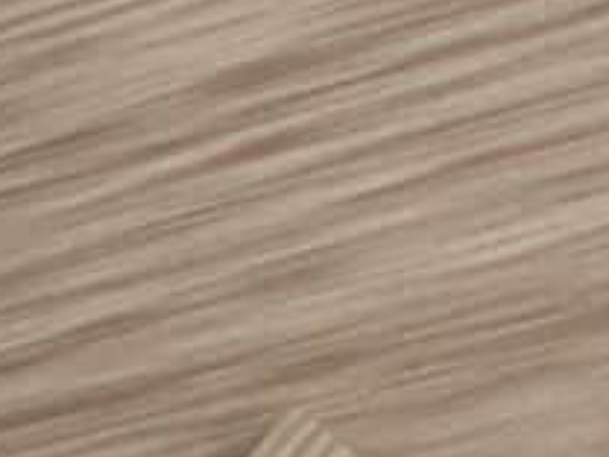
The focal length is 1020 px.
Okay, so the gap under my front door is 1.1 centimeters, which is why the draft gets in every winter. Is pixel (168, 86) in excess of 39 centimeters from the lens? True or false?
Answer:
false
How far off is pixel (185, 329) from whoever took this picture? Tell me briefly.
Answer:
Somewhere near 29 centimeters.
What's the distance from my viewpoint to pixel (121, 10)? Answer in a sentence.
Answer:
It's 32 centimeters away.
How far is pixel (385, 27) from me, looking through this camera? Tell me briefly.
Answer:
Close to 30 centimeters.
